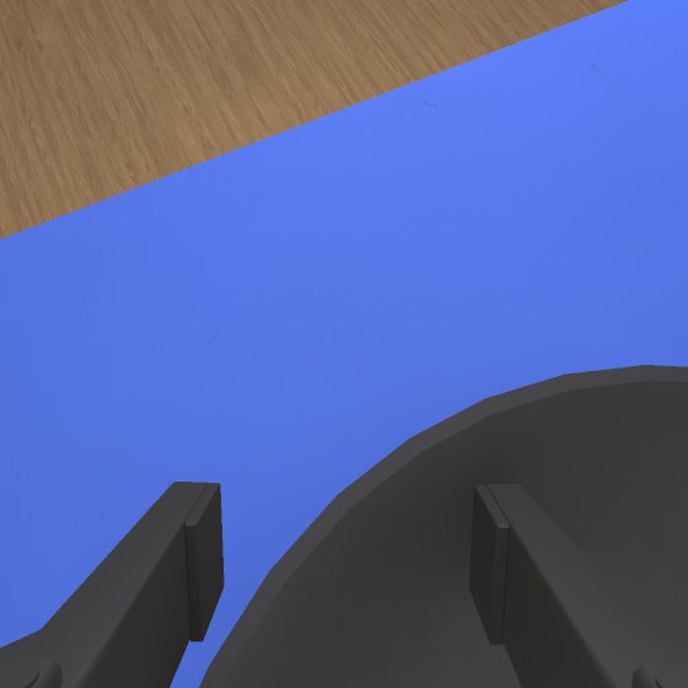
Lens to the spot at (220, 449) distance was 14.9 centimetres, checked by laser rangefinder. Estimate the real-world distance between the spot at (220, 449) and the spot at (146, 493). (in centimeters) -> Straight line: 2.4 centimetres.
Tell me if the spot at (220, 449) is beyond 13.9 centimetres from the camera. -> Yes.
